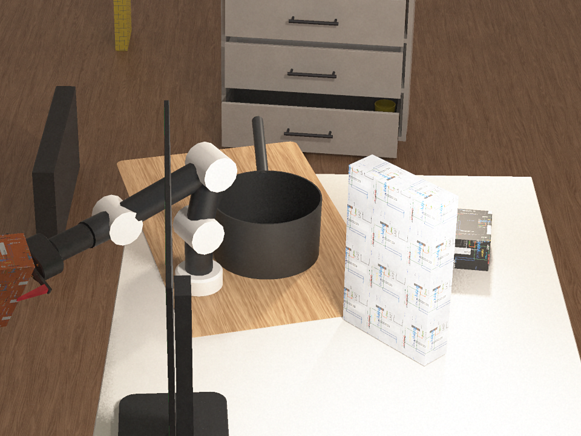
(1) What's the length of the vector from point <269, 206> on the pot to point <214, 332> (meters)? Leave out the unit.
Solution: 0.37
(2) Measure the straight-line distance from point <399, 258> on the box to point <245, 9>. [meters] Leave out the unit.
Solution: 2.4
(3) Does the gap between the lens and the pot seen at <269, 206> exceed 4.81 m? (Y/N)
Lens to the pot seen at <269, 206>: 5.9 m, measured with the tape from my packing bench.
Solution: Y.
